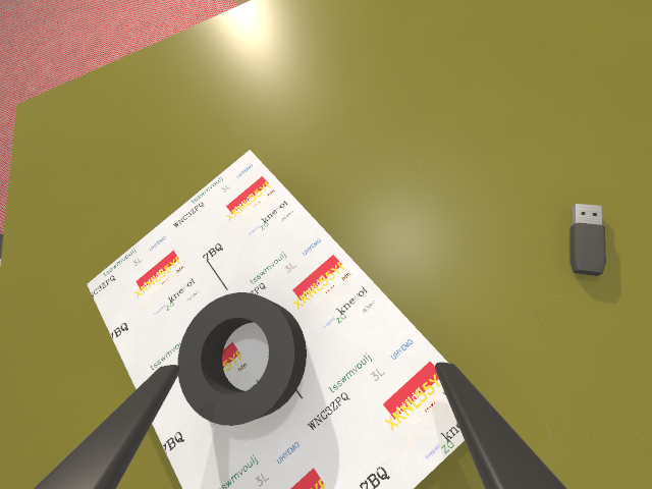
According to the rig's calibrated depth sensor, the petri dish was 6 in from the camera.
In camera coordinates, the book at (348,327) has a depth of 6 in.
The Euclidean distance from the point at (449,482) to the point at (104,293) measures 8 in.
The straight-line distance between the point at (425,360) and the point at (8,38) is 112 in.
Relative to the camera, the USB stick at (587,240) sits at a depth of 7 in.
